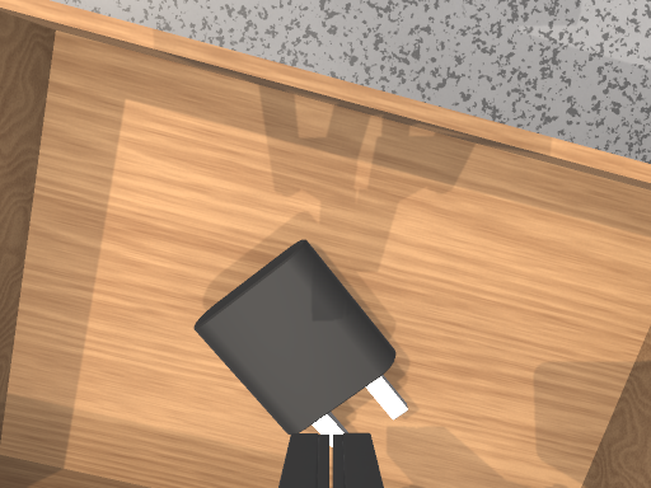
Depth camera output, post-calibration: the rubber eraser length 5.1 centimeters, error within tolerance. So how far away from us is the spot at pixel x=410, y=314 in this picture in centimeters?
Approx. 17.4 centimeters
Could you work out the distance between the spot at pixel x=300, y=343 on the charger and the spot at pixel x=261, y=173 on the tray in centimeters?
Approx. 5.4 centimeters
